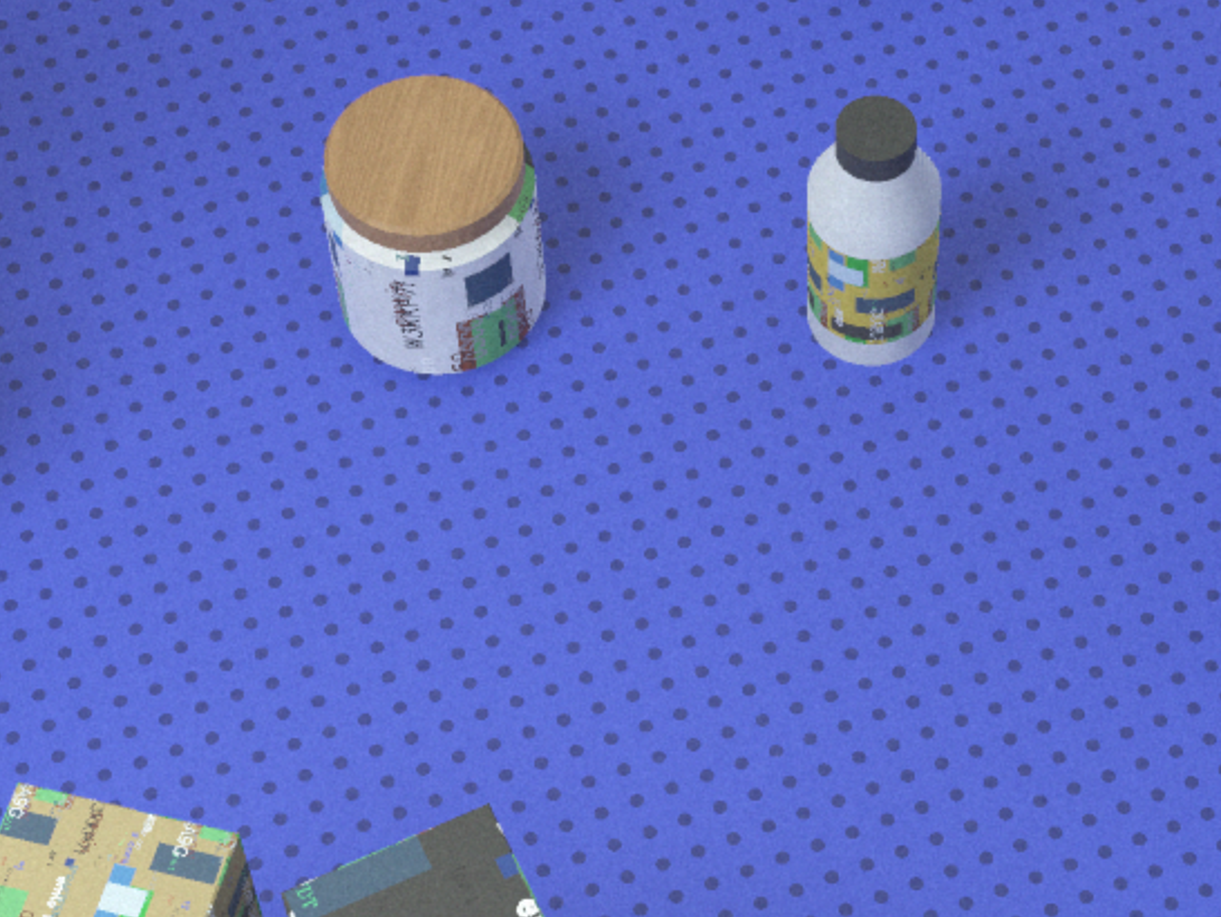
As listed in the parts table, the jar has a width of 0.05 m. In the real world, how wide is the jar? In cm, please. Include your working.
True span = 5.0 cm, as given
No estimate is needed, so the answer is 5.0 cm.
